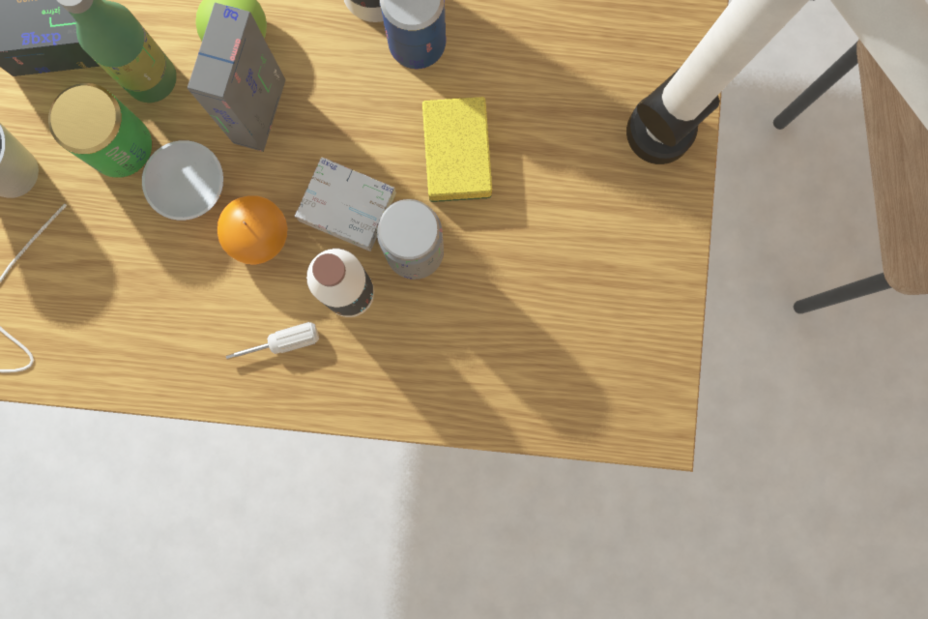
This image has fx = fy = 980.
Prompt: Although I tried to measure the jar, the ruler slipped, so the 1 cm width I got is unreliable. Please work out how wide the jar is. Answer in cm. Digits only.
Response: 6

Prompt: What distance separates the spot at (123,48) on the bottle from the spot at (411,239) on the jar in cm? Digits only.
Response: 34

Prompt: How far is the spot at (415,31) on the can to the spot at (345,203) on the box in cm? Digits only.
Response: 20

